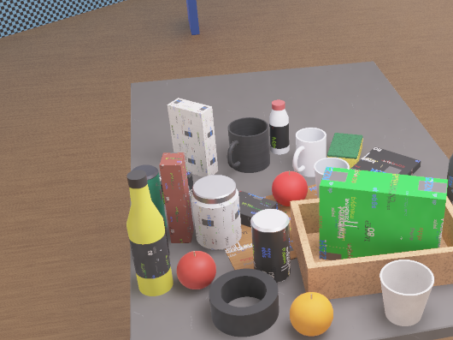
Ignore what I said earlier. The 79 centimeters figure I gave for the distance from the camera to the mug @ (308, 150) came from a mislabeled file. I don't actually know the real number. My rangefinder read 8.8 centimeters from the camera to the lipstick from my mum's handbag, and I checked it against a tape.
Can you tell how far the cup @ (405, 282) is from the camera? 112.7 centimeters
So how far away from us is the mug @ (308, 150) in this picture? 143.8 centimeters
